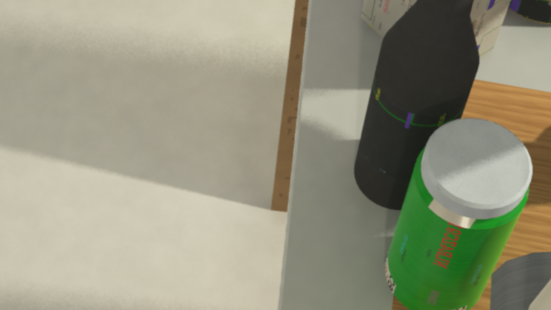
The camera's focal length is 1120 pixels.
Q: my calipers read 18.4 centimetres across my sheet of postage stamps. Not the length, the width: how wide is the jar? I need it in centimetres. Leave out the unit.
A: 6.3
